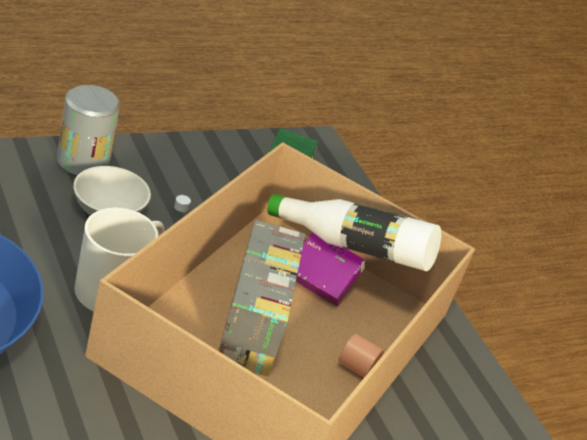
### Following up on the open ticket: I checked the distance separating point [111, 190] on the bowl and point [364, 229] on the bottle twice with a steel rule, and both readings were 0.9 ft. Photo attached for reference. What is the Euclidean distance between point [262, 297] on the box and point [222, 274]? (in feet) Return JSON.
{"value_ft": 0.4}

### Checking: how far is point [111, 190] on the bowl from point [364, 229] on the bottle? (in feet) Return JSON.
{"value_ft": 0.9}

